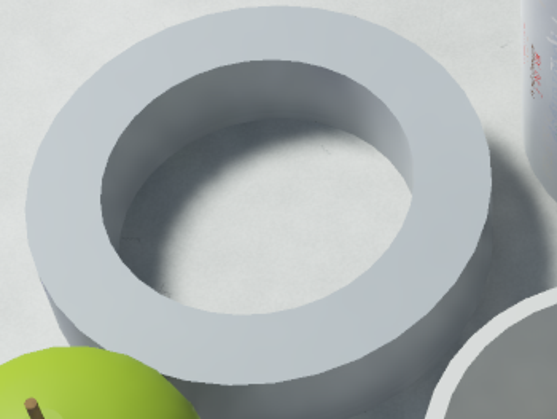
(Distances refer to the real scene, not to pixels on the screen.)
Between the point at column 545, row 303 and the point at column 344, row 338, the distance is 0.103 meters.
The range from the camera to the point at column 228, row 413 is 0.407 meters.
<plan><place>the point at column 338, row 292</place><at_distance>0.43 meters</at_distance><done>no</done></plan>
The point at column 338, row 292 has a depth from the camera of 0.407 meters.
